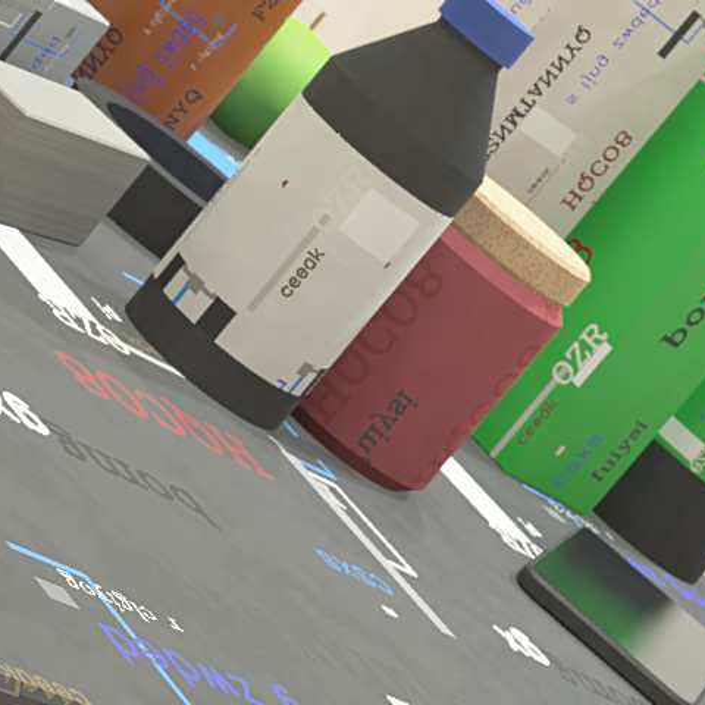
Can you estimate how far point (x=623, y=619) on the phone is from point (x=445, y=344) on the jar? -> about 14.4 centimetres
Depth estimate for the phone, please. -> about 125.7 centimetres
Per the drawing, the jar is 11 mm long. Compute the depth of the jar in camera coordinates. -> about 117.1 centimetres
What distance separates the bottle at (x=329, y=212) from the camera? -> about 111 centimetres
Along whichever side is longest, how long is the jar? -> That 11 mm doesn't fit this picture. I'd estimate 10.7 centimetres.
